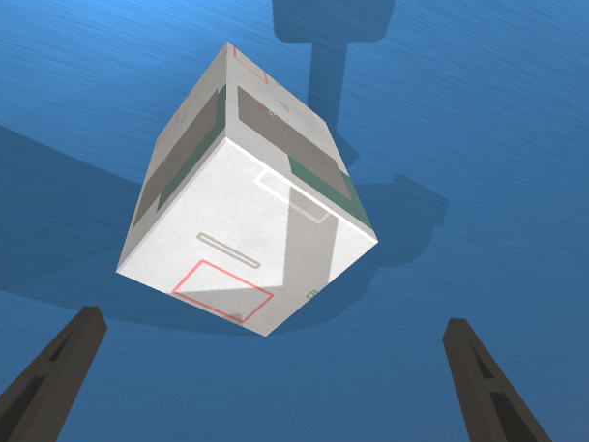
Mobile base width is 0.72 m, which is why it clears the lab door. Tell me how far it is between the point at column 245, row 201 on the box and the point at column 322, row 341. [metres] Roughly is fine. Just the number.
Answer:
0.24
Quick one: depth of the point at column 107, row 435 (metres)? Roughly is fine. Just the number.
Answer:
0.38
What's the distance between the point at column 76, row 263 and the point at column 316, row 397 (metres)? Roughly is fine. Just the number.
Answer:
0.25
